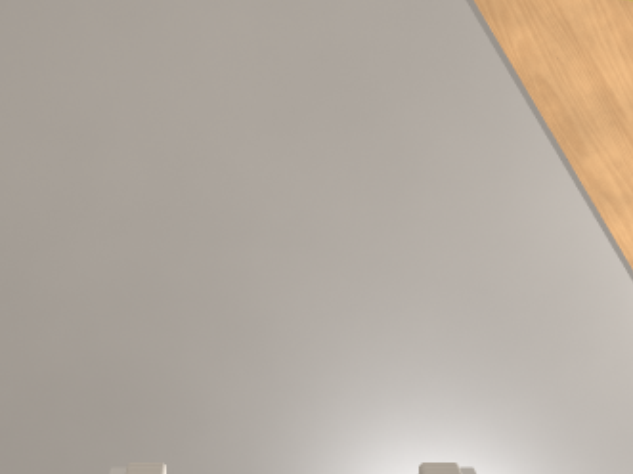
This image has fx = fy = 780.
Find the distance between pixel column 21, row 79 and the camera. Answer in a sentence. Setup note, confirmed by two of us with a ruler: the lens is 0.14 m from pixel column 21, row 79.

The z-distance from the camera to pixel column 21, row 79 is 0.14 m.

